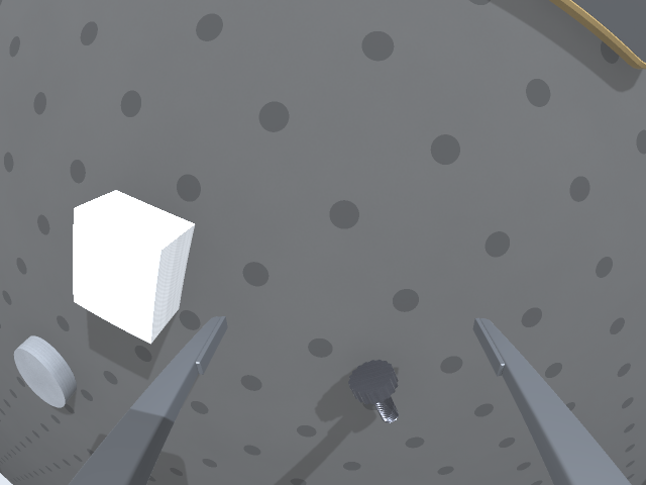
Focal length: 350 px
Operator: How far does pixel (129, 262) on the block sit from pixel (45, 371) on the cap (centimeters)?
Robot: about 13.4 centimeters
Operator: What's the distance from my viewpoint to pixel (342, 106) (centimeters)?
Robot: about 10.5 centimeters
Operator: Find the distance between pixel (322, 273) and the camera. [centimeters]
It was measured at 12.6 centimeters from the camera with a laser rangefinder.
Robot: 12.6 centimeters
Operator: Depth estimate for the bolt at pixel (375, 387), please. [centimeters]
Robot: about 12.2 centimeters
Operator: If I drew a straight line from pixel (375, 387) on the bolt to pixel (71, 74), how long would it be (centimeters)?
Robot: about 17.8 centimeters
